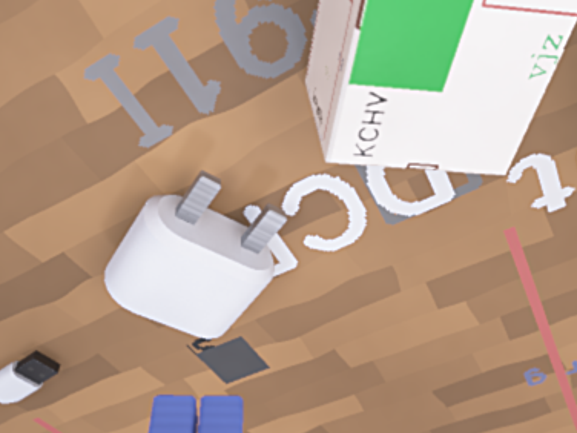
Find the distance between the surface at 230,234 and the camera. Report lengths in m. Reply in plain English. The distance between the lens and the surface at 230,234 is 0.162 metres.
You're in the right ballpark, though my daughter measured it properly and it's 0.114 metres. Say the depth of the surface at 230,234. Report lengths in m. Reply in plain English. The camera sees the surface at 230,234 at a depth of 0.114 metres.
